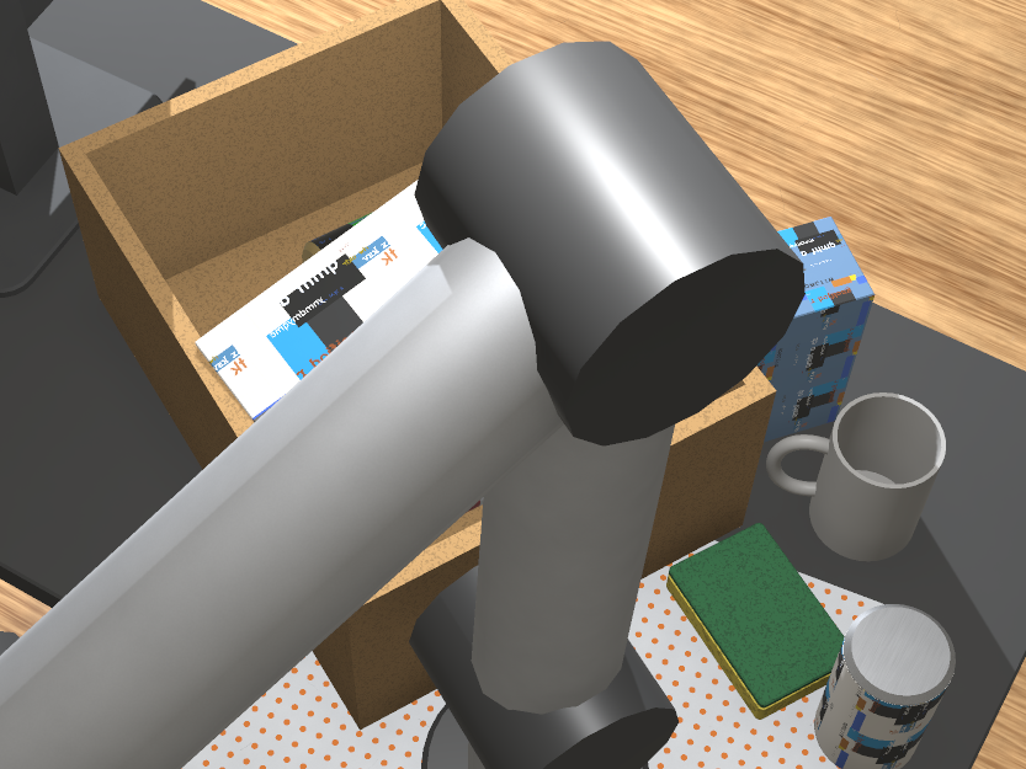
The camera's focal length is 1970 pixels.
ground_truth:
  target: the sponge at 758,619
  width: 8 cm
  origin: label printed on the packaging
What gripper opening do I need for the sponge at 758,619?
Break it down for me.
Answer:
Physical span = 8.0 cm (as stated)
So the width is 8.0 cm.
